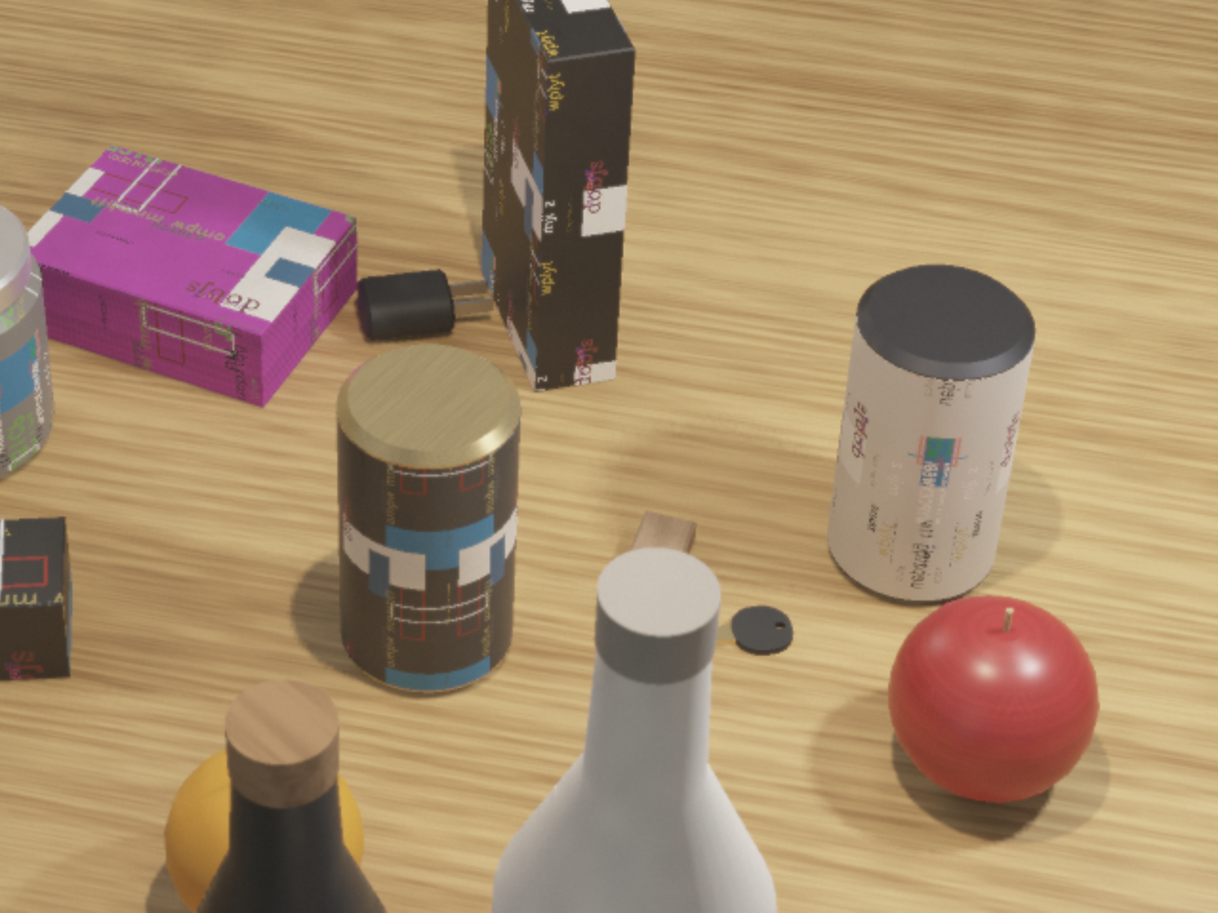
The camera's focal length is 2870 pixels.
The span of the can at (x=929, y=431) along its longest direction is 13.3 centimeters.
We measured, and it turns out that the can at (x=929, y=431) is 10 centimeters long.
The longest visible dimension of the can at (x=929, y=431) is 10 centimeters.
